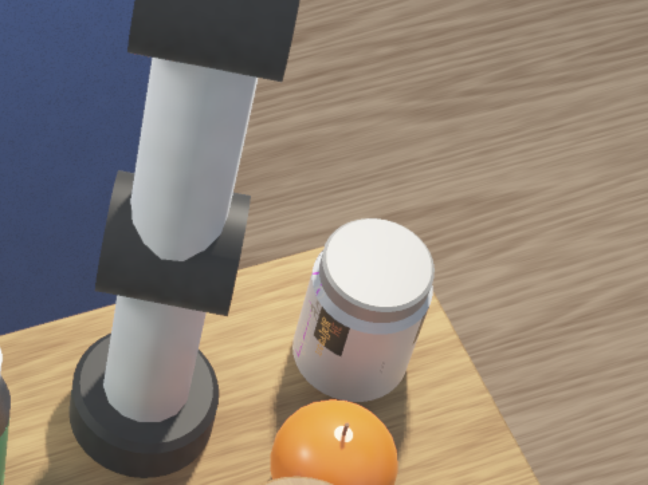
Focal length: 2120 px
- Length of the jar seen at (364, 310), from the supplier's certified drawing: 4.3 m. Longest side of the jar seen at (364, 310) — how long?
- It looks closer to 4.3 inches, so I'd double-check that 4.3 m.
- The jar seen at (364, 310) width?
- I'd put it at 2.5 inches.
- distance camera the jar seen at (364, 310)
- Its depth is about 44.9 inches.
